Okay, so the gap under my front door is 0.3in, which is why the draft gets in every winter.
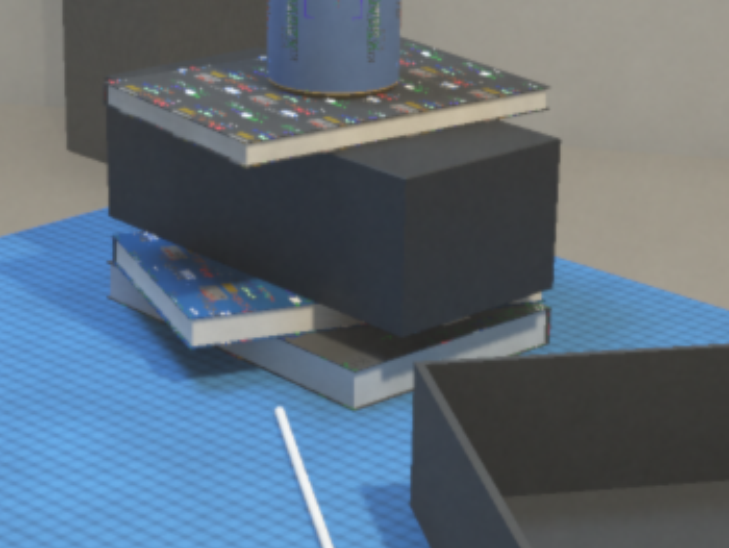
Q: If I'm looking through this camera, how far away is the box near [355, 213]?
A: about 44.9in
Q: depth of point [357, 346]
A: about 46in
